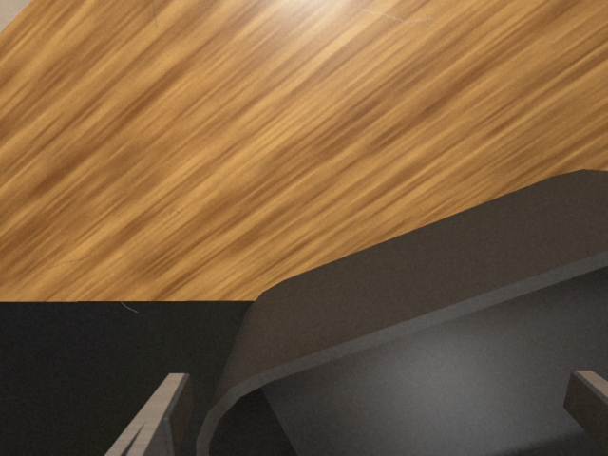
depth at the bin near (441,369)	21.9cm.
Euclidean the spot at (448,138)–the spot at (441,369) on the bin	14cm.
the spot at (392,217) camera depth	19.8cm.
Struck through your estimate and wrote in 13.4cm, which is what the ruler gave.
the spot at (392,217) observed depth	13.4cm.
